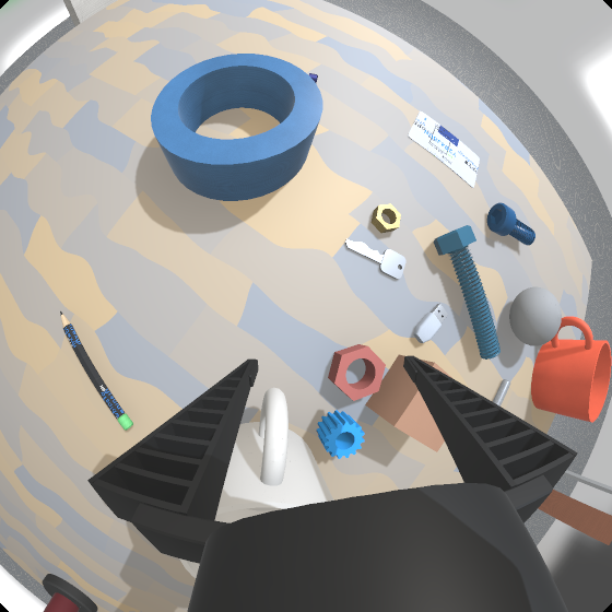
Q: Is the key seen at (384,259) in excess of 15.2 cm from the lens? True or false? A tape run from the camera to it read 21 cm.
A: true
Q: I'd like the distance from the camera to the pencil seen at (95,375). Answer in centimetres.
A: The depth is 15.9 cm.
